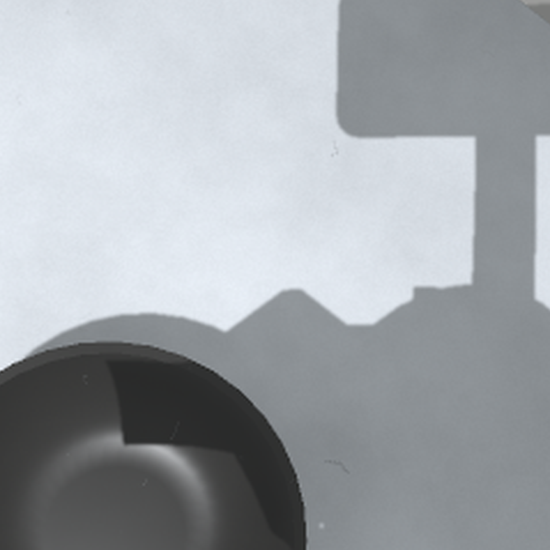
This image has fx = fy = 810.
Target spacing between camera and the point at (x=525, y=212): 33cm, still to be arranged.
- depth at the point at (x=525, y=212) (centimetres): 26
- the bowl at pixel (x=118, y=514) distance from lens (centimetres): 21.8
